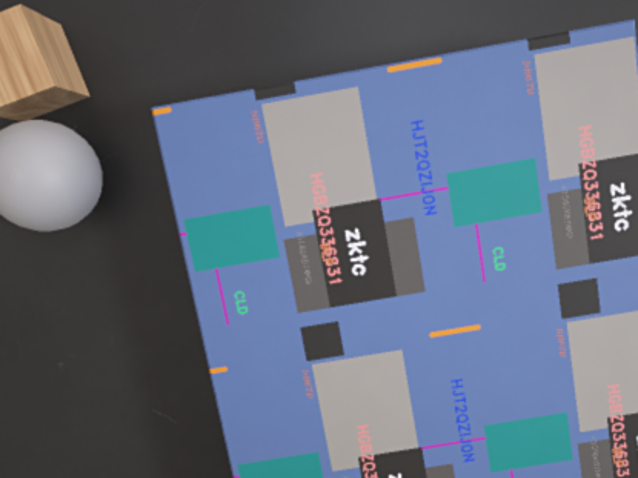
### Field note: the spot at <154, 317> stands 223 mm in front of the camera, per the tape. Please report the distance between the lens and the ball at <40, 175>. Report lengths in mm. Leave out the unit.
188

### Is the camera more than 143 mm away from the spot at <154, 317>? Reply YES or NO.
YES.

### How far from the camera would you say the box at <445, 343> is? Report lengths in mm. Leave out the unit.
169

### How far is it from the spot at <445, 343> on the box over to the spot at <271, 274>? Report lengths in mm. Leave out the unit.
51

